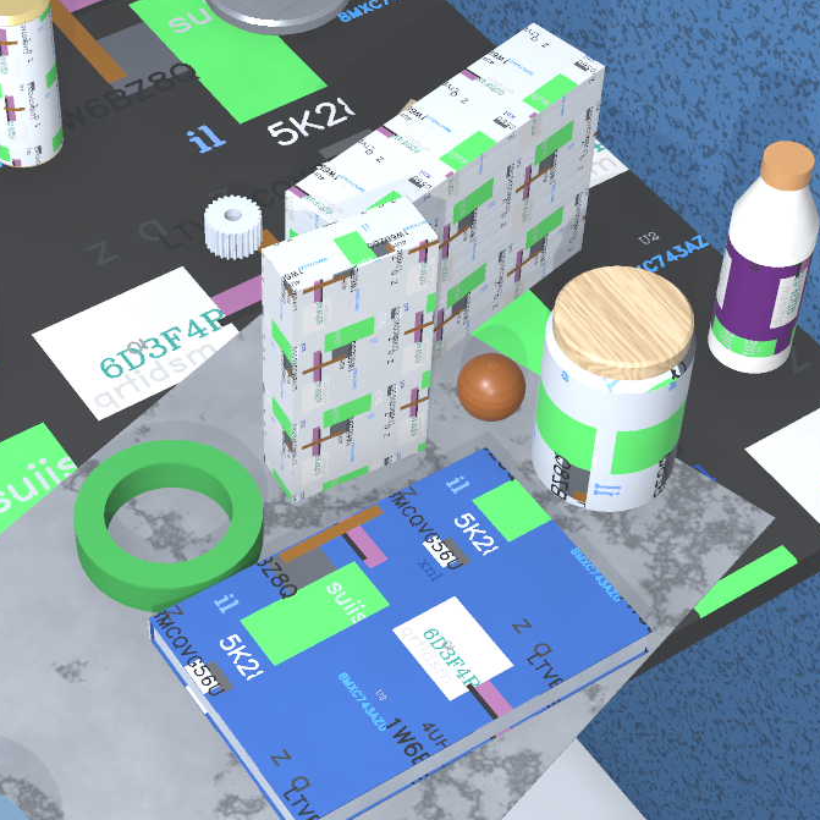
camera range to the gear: 5 feet.
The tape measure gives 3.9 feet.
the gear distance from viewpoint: 3.9 feet.
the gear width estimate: 0.1 feet.
